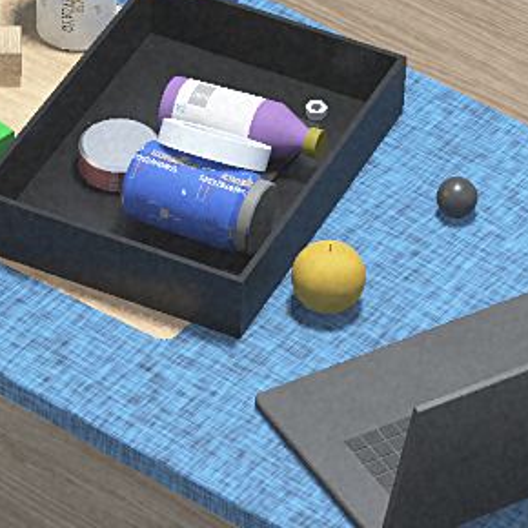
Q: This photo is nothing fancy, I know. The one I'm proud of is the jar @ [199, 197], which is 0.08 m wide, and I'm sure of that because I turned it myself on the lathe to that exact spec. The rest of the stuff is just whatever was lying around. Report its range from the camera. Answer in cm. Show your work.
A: Actual span ~ 8.0 cm (your figure)
Opposite edges: (186, 235), (211, 160)
Span in pixels = sqrt((211 - 186)**2 + (235 - 160)**2) = 79 px
Focal length ~ 4500 px
Depth = focal length * actual span / span in pixels = 4500 * 8.0 / 79 = 455.7 cm
